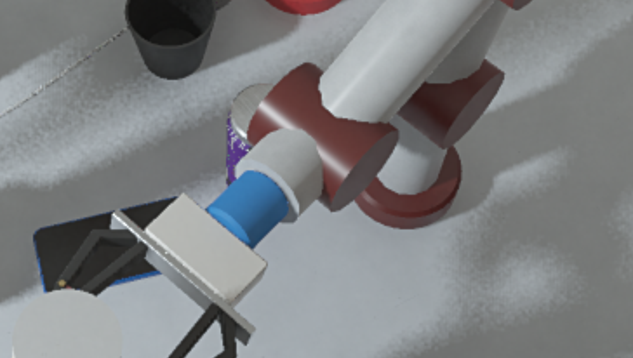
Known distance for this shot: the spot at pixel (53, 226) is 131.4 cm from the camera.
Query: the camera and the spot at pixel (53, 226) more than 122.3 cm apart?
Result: Yes.
